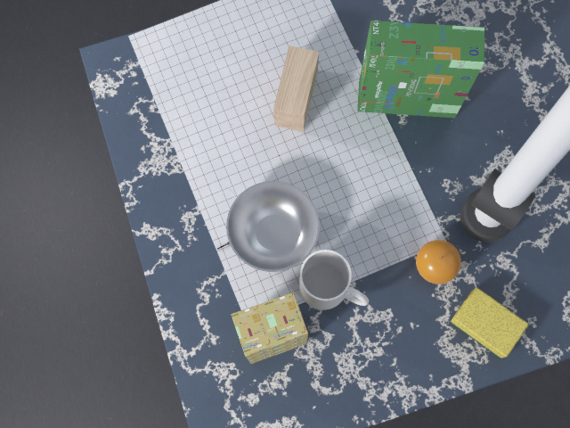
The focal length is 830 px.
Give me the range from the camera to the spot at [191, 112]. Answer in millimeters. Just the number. 1389
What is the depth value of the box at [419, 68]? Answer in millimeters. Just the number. 1202
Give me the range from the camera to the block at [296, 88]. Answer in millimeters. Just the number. 1314
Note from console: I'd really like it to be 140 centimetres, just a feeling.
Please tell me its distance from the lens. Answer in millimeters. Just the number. 1314
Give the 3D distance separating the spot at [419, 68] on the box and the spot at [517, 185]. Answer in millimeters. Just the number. 220
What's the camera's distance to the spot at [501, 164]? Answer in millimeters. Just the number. 1363
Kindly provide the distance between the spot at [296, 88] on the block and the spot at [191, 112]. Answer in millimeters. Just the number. 190
